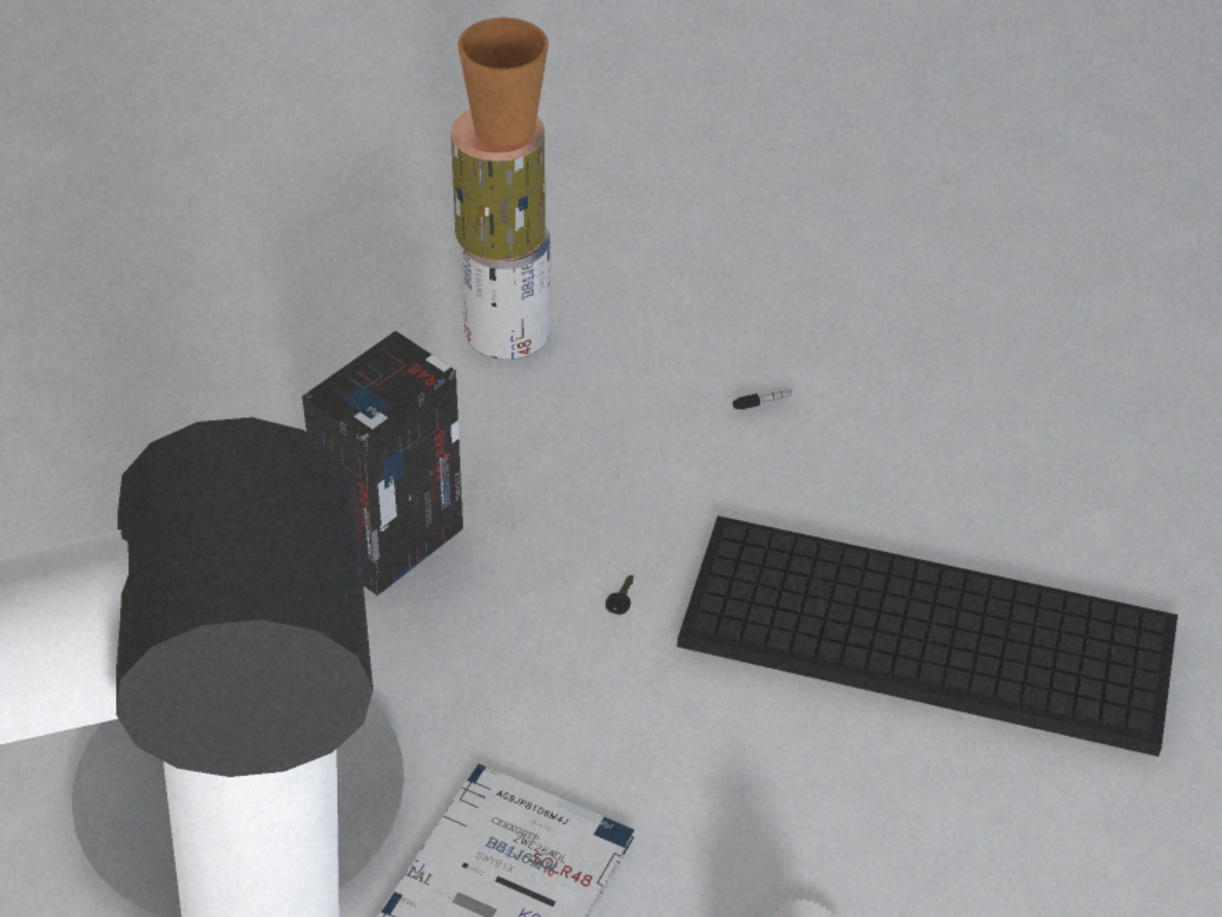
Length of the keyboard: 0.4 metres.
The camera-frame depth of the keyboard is 1.8 metres.
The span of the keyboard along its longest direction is 0.4 metres.
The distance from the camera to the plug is 2 metres.
